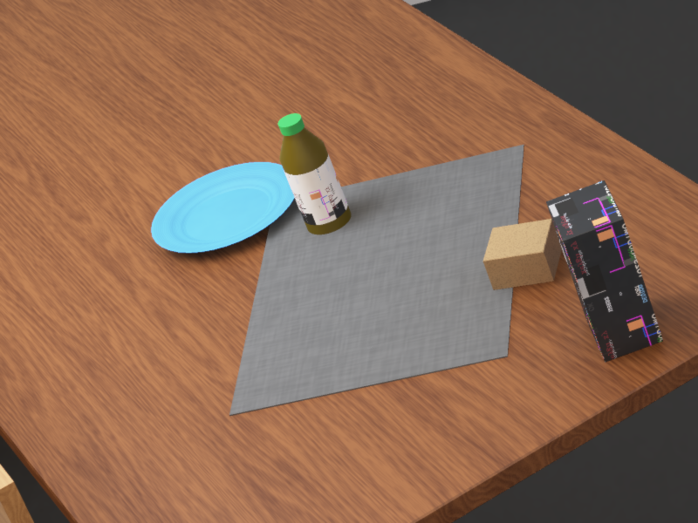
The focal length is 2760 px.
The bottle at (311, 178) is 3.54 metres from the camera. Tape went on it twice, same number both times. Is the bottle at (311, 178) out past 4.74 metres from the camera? No
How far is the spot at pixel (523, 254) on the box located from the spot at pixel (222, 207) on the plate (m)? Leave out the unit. 0.57
